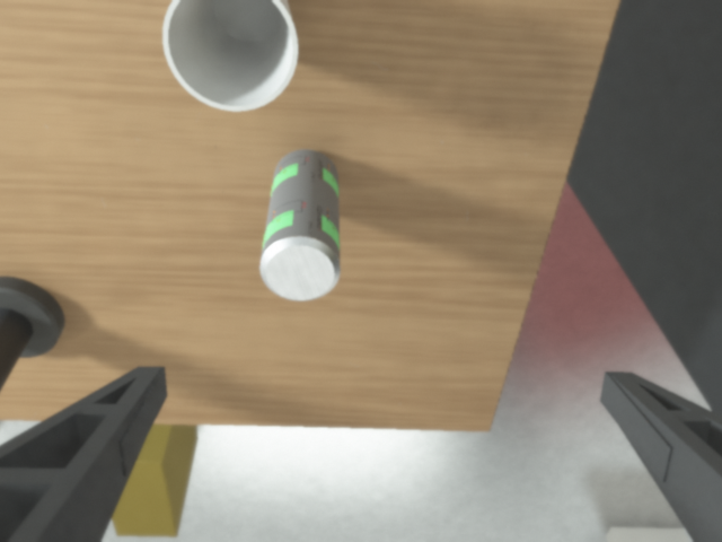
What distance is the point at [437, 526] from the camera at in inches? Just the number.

98.8

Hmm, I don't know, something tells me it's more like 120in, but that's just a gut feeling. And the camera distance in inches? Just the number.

98.8

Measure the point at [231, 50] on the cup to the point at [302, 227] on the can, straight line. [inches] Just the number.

5.4

